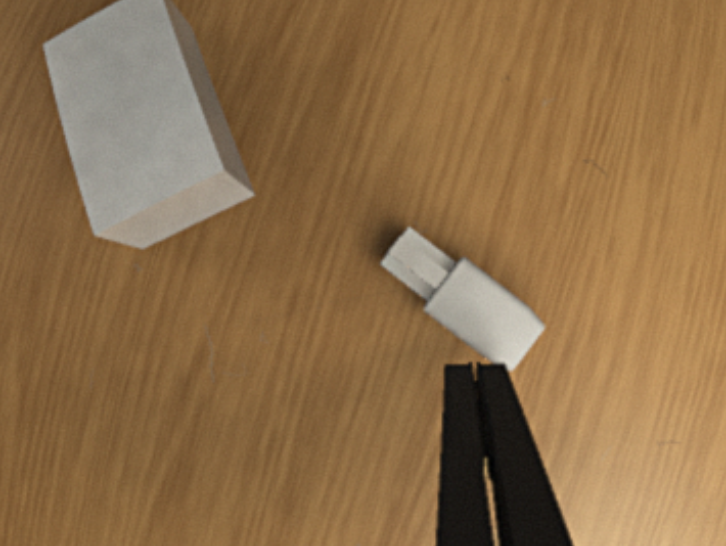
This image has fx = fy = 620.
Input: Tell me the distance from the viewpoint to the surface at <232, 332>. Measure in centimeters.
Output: Its depth is about 16.5 centimeters.
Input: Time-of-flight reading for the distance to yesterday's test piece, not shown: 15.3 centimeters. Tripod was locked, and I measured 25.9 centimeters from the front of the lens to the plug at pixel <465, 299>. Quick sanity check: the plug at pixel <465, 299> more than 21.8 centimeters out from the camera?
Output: Yep
